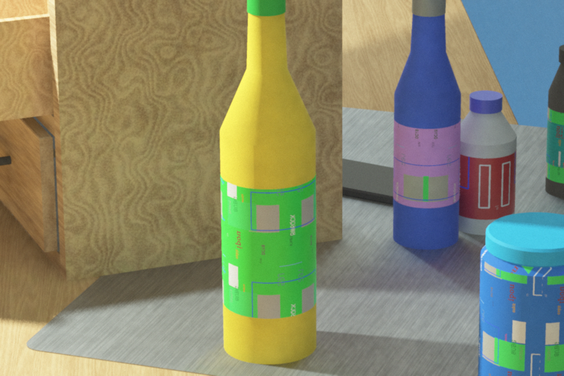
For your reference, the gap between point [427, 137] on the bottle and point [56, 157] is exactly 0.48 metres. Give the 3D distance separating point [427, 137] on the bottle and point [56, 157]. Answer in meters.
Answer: 0.48 metres
